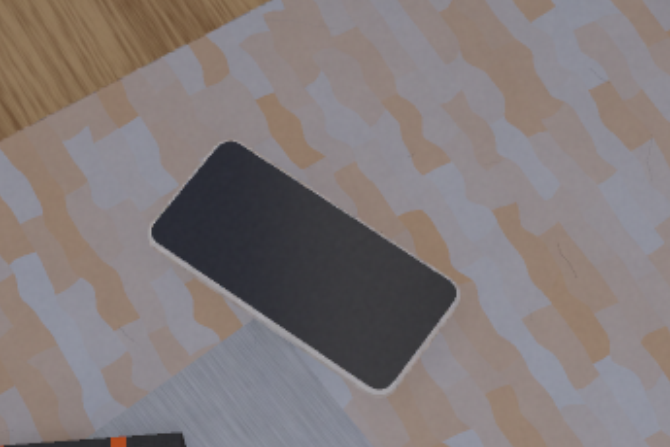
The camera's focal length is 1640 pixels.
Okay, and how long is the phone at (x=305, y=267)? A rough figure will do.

About 14cm.

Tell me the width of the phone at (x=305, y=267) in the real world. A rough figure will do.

Around 7cm, I'd say.

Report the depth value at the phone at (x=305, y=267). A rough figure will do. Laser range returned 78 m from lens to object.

78 m can't be right. It looks like about 78cm.

